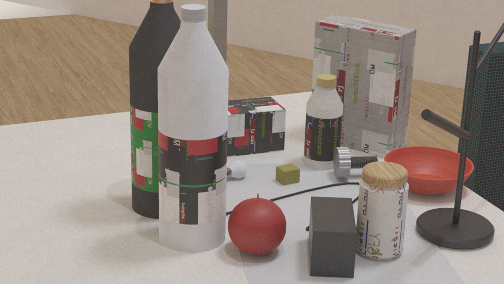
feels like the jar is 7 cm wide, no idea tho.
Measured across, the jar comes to 6 cm.
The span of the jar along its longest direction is 12 cm.
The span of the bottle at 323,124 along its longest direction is 15 cm.
